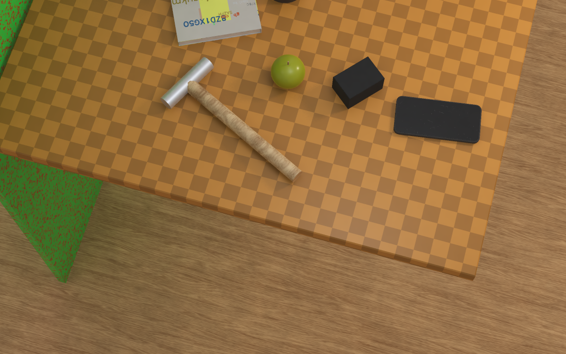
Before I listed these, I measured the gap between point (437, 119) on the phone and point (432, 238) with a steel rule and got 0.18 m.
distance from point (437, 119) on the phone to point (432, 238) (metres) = 0.18
